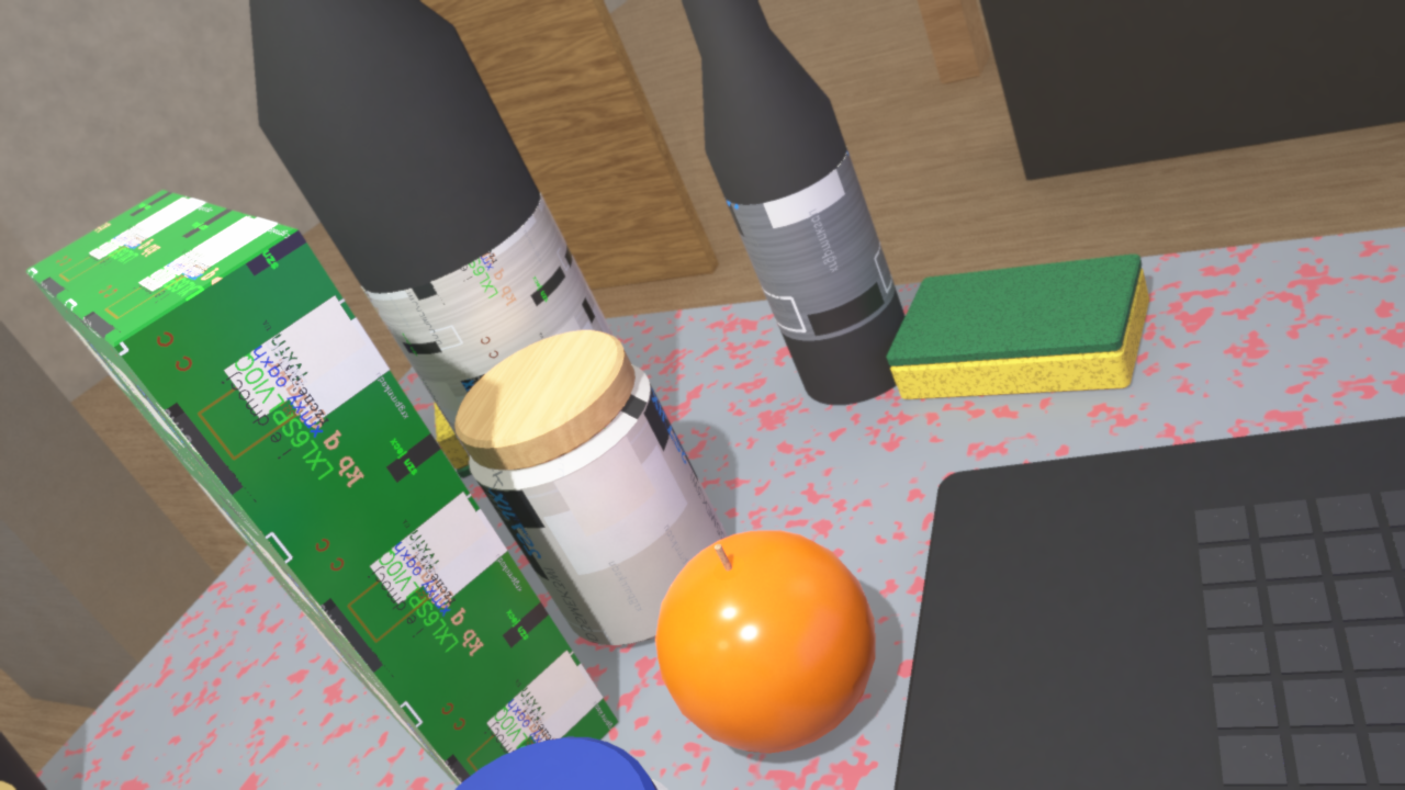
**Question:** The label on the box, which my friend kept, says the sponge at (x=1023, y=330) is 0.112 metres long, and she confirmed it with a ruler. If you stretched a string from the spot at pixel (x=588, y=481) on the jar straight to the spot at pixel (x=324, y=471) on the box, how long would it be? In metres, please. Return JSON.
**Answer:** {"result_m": 0.107}

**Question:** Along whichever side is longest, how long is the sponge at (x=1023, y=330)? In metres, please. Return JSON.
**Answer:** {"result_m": 0.112}

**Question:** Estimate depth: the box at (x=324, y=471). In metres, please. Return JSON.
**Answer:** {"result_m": 0.348}

